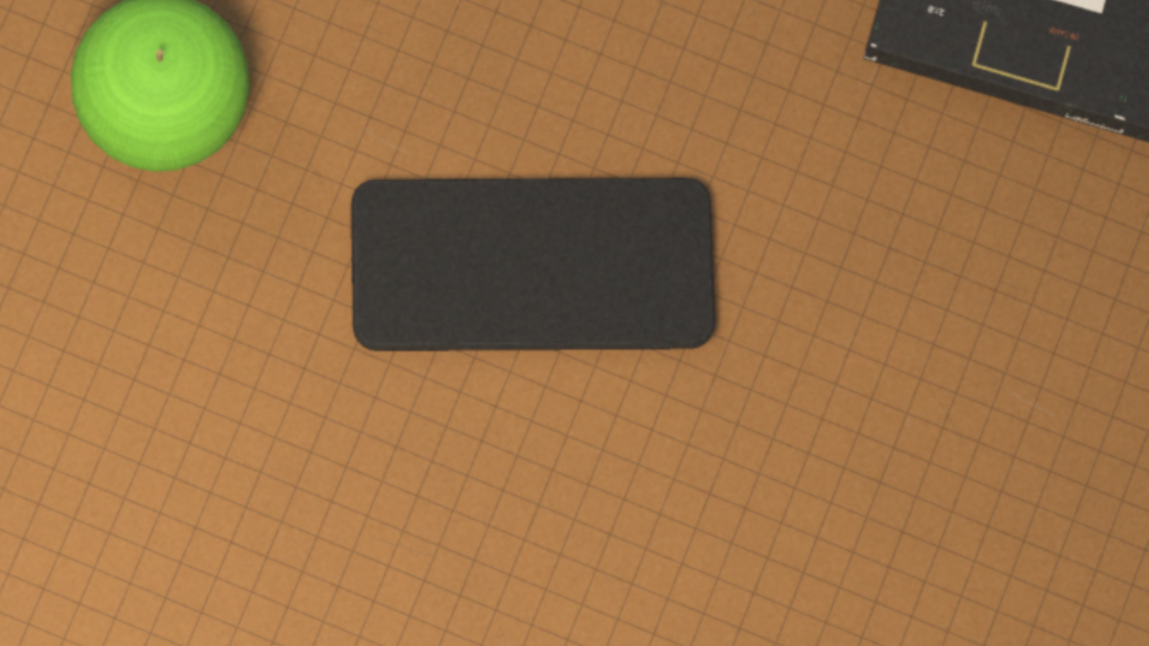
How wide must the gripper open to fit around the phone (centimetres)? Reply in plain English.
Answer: Close to 8 centimetres.
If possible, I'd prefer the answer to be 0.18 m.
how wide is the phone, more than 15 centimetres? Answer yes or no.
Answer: No
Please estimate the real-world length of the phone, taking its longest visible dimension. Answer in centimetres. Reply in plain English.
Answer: 16 centimetres or so.
